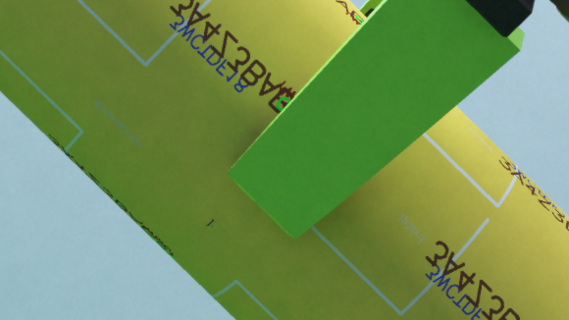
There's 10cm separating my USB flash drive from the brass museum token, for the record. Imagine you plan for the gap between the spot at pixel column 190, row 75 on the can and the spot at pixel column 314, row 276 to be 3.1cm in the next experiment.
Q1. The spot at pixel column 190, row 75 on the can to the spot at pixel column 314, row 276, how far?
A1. roughly 3.8cm

